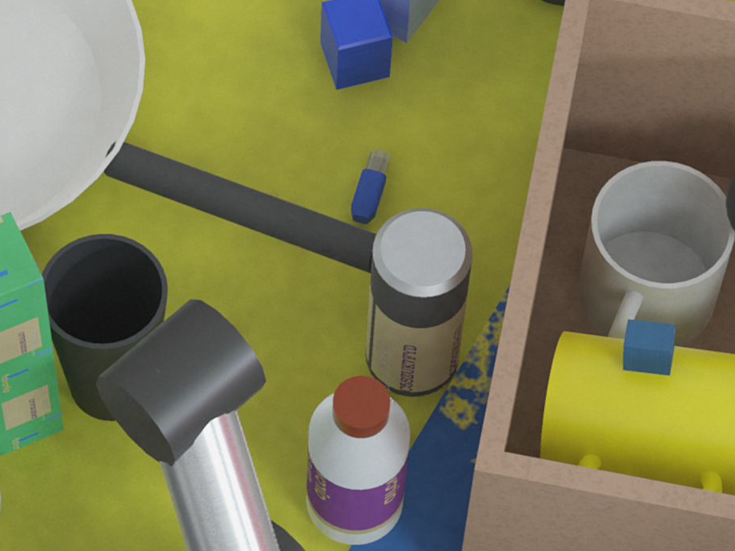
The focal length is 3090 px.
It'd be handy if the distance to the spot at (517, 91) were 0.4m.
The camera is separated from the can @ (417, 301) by 1.6m.
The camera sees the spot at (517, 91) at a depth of 1.8m.
